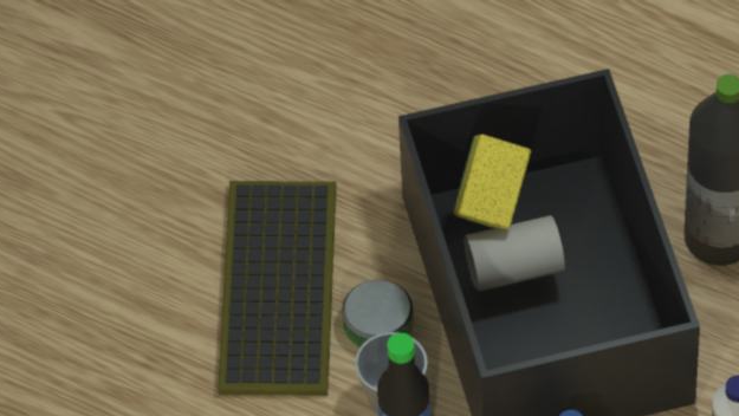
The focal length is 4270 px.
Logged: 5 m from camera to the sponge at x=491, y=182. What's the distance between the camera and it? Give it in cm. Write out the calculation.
Distance ≈ 500.0 cm (from the question)
No estimate is needed, so the answer is 500.0 cm.
